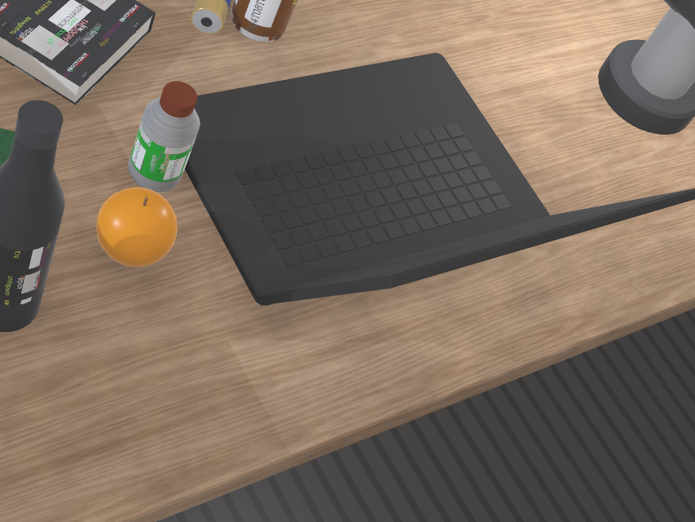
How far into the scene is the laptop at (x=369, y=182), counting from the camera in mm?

1218 millimetres

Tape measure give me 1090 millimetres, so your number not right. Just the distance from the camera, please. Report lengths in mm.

1090 millimetres

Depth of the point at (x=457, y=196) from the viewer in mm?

1114 millimetres

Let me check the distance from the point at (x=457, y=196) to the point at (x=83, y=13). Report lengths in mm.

360 millimetres

